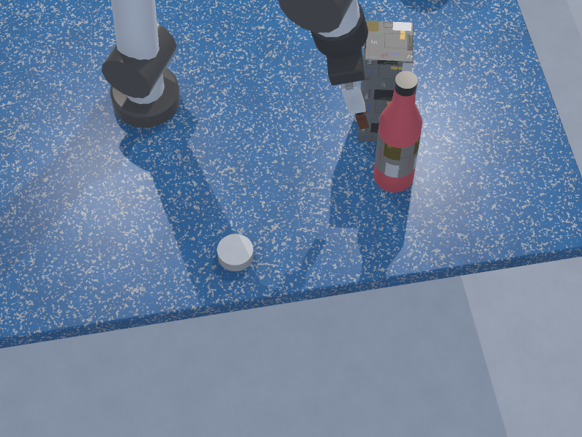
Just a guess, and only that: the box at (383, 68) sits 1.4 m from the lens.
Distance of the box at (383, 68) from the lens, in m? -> about 1.71 m
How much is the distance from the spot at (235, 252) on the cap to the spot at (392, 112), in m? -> about 0.3 m
